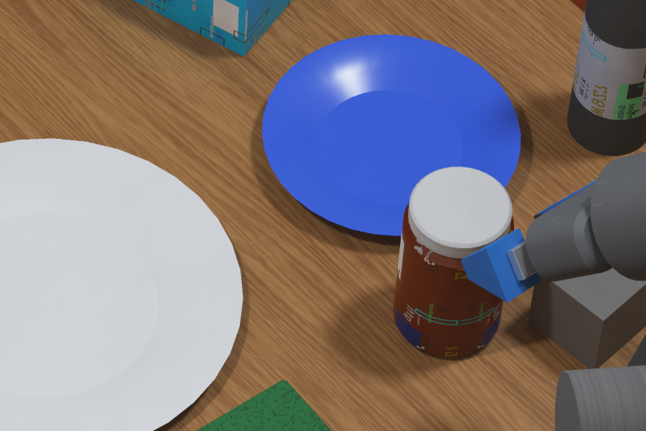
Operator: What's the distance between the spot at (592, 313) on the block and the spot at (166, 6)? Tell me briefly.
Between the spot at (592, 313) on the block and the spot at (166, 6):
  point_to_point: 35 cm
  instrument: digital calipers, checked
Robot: It's 35 cm.
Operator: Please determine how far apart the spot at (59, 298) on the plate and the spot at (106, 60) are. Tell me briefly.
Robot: 18 cm
